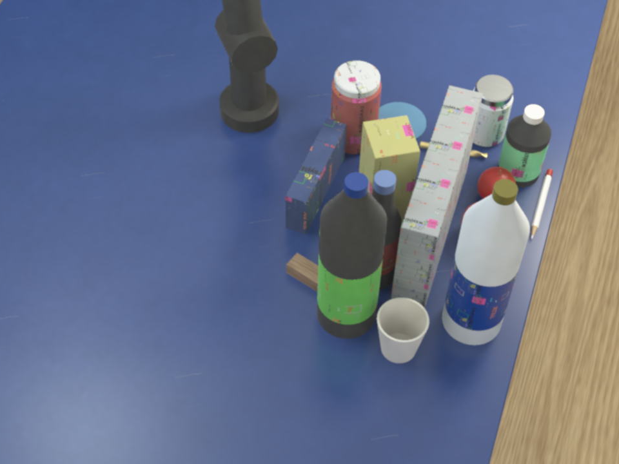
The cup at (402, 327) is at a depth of 1.5 metres.
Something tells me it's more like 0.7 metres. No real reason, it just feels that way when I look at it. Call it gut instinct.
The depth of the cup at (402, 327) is 1.5 metres.
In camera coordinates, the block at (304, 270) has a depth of 1.6 metres.
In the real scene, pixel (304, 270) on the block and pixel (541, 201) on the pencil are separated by 0.4 metres, point to point.
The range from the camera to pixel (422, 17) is 1.9 metres.
